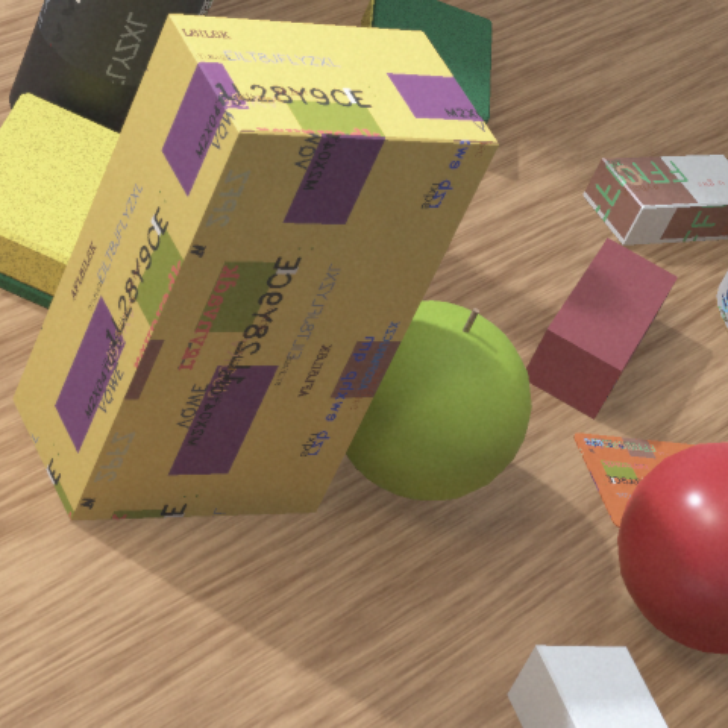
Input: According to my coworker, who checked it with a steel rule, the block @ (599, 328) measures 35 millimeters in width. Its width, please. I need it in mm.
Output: The width of the block @ (599, 328) is 35 millimeters.
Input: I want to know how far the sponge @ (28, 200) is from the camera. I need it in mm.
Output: The range from the camera to the sponge @ (28, 200) is 1170 millimeters.
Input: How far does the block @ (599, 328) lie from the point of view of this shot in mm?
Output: Seen from the camera, the block @ (599, 328) lies at a depth of 1249 millimeters.
